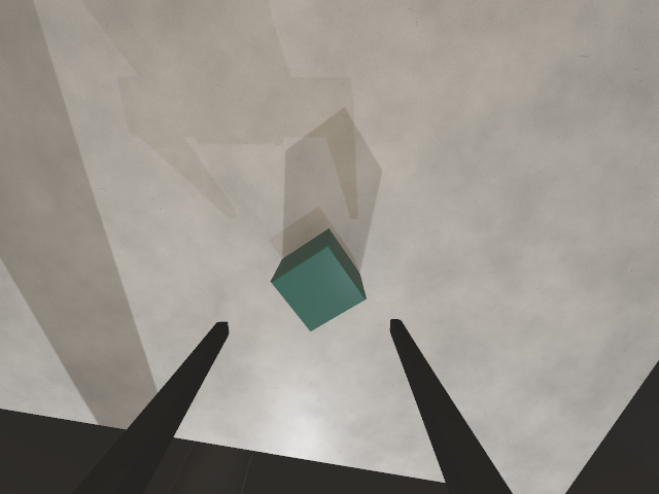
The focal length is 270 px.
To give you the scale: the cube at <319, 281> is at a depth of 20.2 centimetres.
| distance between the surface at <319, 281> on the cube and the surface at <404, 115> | 14.9 centimetres |
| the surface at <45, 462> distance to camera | 154.2 centimetres |
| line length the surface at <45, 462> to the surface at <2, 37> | 237.7 centimetres |
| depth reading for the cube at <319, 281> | 20.2 centimetres |
